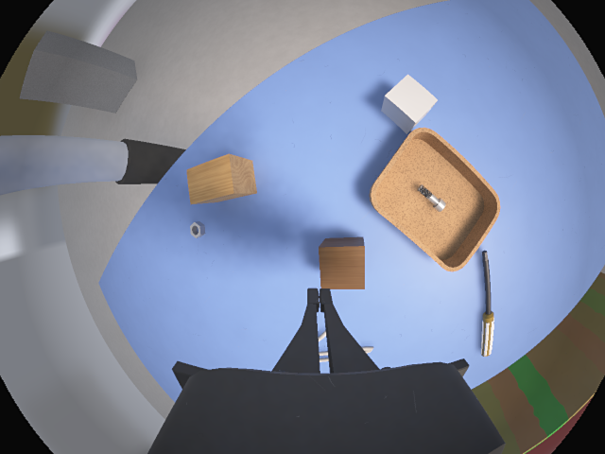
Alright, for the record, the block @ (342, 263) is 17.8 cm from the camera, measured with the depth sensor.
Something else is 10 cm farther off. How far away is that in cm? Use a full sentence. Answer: It works out to 27.8 cm.
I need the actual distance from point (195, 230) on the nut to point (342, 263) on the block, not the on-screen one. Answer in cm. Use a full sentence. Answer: A string stretched from point (195, 230) on the nut to point (342, 263) on the block would measure 20.1 cm.
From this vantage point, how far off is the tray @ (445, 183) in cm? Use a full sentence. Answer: The camera sees the tray @ (445, 183) at a depth of 17.6 cm.
